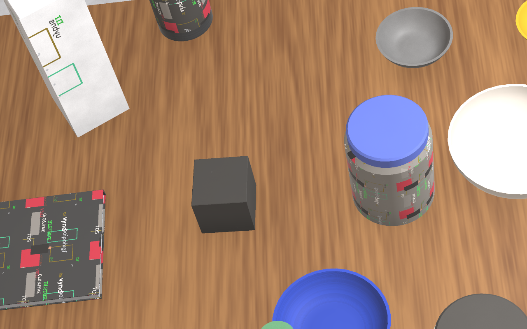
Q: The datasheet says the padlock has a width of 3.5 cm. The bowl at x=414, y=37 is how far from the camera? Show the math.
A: Actual span ≈ 8.7 cm
Edges: (375, 37), (452, 37)
Span in pixels = 452 − 375 = 77 px
Focal length ≈ 1120 px
Depth = focal length × actual span / span in pixels = 1120 × 8.7 / 77 = 126.5 cm
